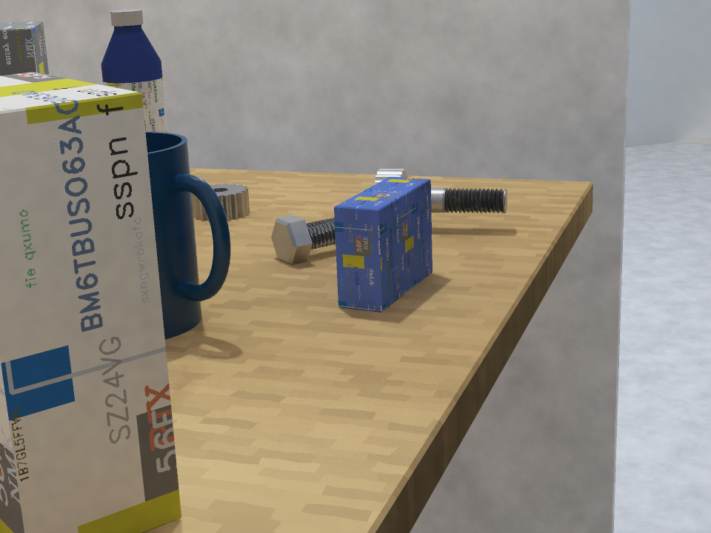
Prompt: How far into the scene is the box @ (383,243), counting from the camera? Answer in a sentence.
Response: Relative to the camera, the box @ (383,243) sits at a depth of 27.2in.

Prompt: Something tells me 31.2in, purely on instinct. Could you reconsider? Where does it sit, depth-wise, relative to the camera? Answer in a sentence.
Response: The depth of the box @ (383,243) is 27.2in.

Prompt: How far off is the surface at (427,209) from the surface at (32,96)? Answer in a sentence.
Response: Taking depth into account, the surface at (32,96) and the surface at (427,209) are 15in apart.

